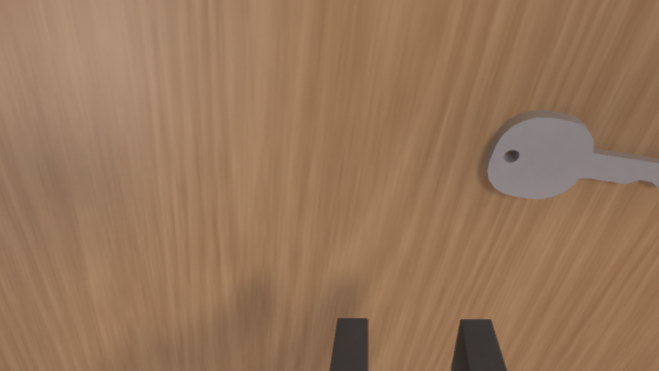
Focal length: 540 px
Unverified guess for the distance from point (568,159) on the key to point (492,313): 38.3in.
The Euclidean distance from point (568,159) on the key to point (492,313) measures 2.7in.
